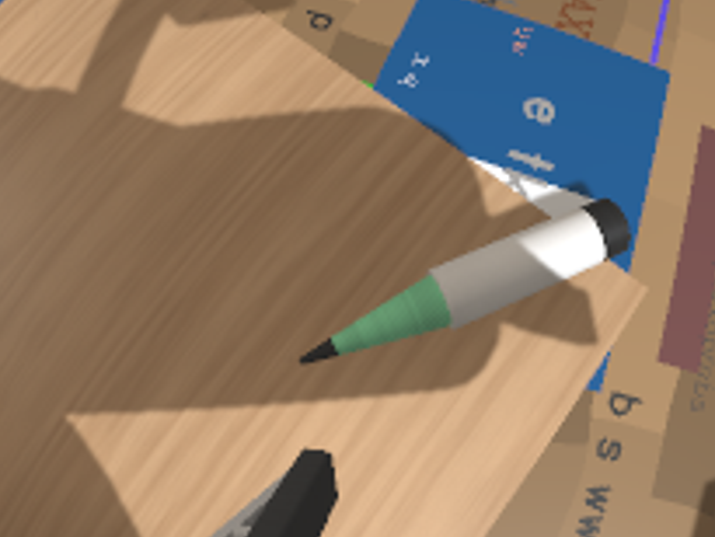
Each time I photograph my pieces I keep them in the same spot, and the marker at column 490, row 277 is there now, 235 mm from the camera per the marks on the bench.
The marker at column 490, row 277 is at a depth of 235 mm.
